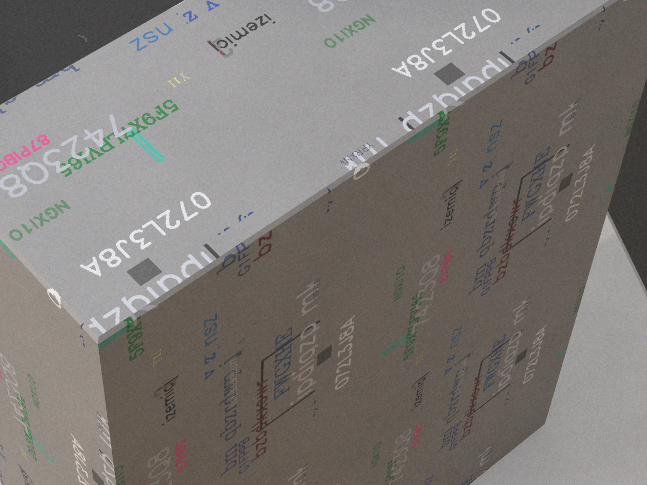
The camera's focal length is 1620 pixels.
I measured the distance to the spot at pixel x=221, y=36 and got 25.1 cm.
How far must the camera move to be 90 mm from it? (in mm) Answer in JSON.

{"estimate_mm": 161}

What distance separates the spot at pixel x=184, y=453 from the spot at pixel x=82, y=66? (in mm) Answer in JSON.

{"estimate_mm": 63}

